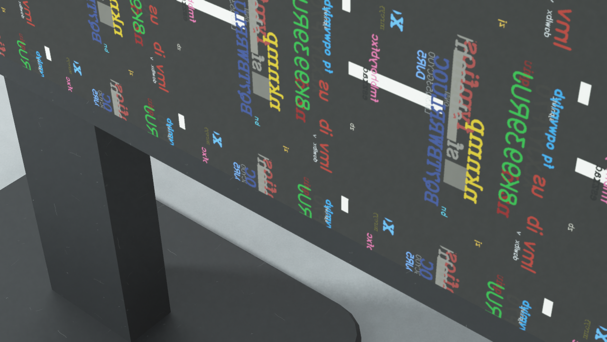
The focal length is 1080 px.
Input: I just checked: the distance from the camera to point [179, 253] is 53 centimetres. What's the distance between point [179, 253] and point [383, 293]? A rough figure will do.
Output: 10 centimetres
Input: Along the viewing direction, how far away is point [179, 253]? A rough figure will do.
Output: 53 centimetres
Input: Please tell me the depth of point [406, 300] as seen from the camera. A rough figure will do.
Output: 52 centimetres
